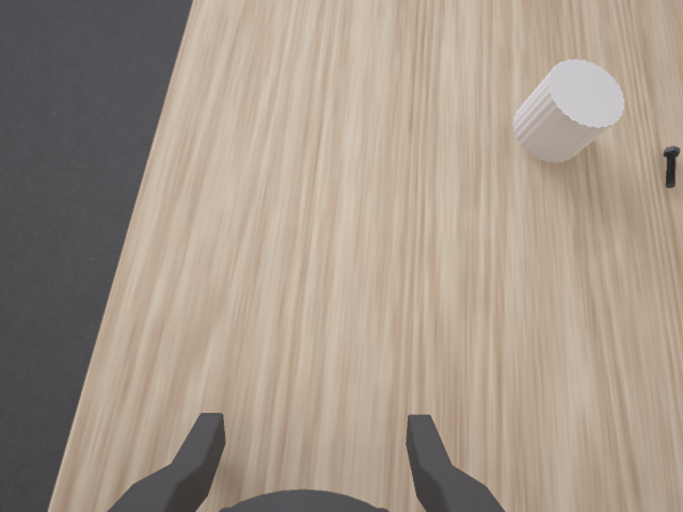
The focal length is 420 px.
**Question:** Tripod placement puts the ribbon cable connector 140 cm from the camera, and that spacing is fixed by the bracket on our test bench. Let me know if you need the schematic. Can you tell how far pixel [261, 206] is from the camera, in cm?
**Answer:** approximately 18.2 cm

